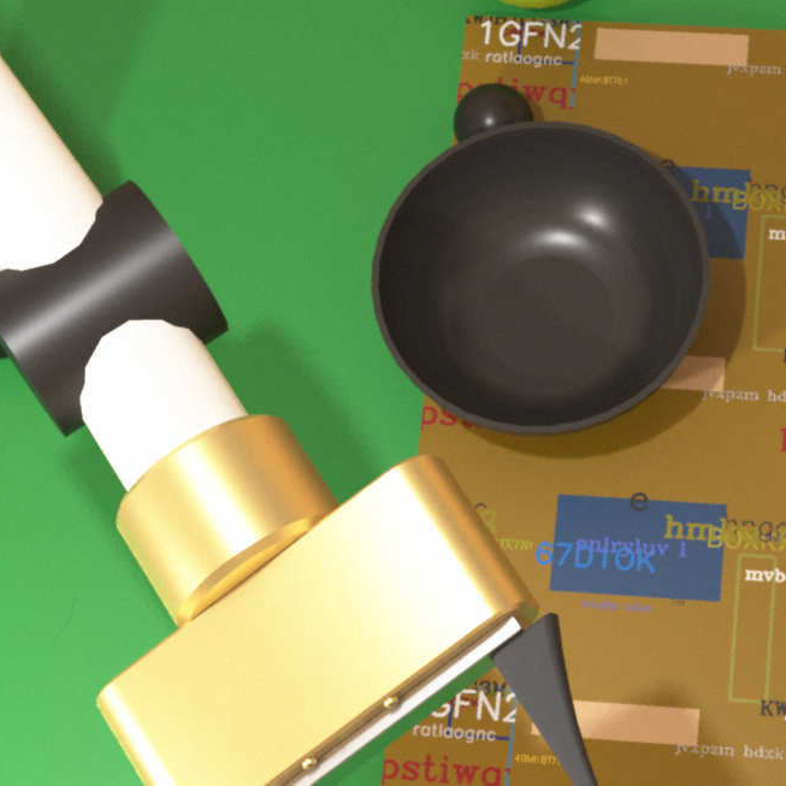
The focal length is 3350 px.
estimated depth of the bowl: 1.44 metres
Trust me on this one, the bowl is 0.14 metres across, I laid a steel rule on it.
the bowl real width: 0.14 metres
